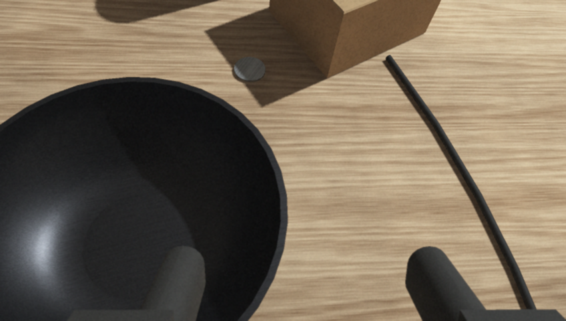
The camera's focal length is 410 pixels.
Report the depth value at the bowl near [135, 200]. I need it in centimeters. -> 21.5 cm
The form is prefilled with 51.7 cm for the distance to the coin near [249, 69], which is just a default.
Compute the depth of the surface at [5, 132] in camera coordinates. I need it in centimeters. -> 18.2 cm
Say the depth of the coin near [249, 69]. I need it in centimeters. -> 26.9 cm
